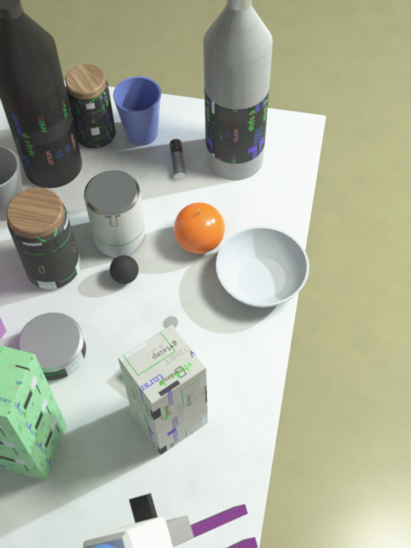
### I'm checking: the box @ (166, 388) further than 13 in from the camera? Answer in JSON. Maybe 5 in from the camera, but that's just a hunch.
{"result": true}

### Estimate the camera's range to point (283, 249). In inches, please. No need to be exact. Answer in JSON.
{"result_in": 45}

